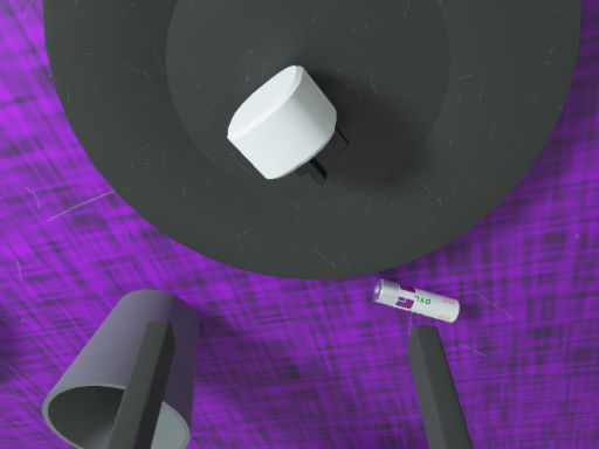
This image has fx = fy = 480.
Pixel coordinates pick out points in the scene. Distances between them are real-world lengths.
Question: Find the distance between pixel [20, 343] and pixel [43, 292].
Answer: Around 6.4 cm.

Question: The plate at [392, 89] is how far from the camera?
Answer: Around 21.6 cm.

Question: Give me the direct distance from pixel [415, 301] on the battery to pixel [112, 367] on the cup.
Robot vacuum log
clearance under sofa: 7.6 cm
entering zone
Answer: Around 17.1 cm.

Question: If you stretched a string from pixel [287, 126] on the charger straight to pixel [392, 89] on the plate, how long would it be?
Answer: Around 6 cm.

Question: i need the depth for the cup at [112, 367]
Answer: Around 25 cm.

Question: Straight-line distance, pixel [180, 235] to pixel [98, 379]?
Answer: Around 8.3 cm.

